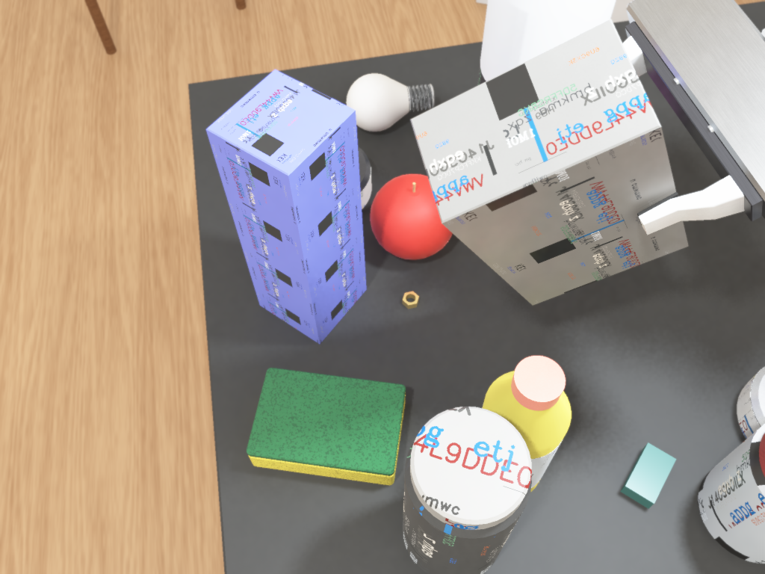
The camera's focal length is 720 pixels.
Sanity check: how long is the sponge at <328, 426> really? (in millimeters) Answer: About 110 mm
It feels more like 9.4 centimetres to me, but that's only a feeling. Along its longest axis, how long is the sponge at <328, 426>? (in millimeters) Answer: About 110 mm
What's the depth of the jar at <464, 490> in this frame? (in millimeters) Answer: About 386 mm
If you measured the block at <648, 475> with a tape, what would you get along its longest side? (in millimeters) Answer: About 43 mm
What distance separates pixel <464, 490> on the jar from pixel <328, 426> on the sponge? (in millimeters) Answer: About 173 mm
